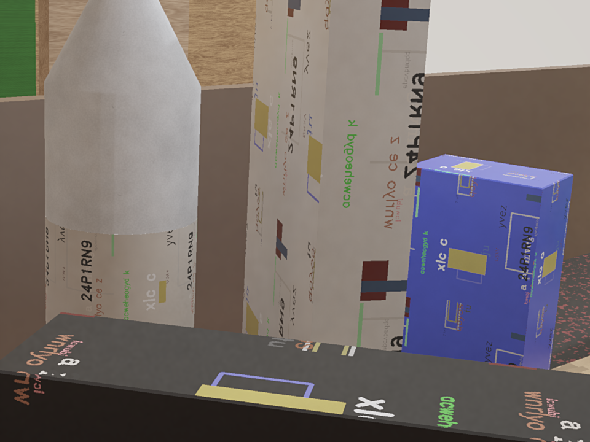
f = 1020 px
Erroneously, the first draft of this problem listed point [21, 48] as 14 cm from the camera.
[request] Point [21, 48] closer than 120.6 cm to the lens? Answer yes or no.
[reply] No.
